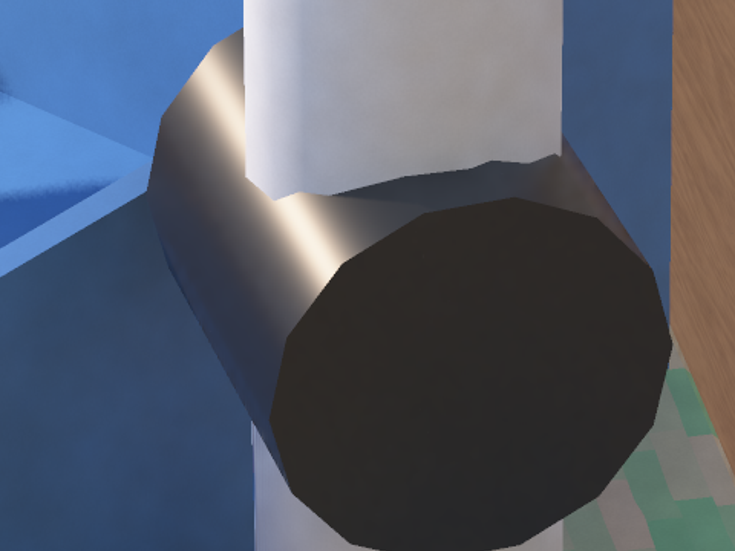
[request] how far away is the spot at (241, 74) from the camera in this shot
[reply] 1.85 m
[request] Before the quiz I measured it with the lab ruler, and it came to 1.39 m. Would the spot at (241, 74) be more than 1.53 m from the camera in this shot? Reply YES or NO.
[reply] NO
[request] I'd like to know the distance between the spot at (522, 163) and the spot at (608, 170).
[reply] 0.21 m
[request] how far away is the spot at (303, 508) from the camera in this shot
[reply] 1.39 m
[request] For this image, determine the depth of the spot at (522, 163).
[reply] 1.35 m
